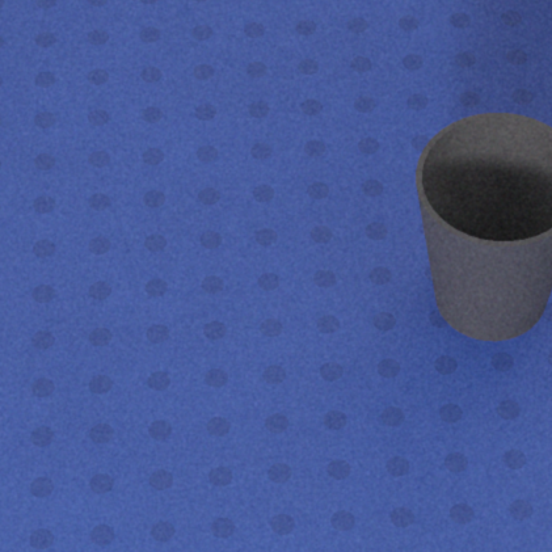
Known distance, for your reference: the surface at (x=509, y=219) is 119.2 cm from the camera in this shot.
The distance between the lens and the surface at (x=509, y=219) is 119.2 cm.
